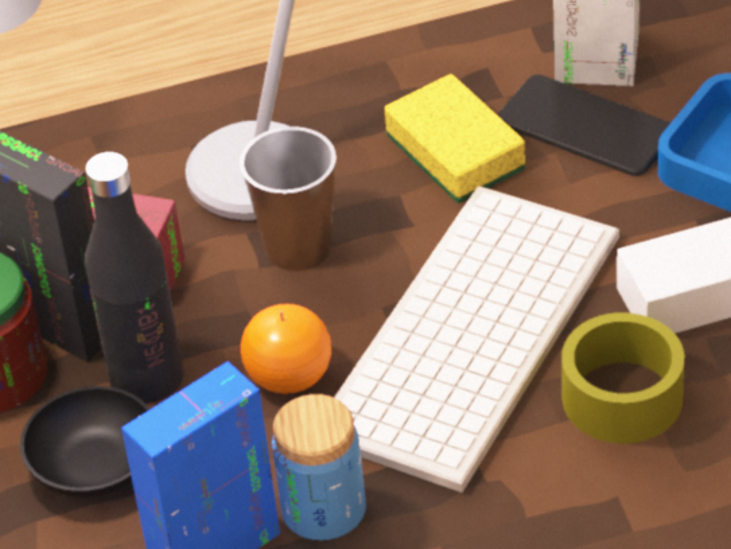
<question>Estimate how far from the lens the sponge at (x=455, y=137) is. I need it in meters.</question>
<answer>2.18</answer>
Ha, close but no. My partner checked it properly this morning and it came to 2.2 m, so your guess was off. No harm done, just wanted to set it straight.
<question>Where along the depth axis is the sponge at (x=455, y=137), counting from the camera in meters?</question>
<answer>2.2</answer>
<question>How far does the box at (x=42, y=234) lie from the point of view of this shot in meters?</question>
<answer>2</answer>
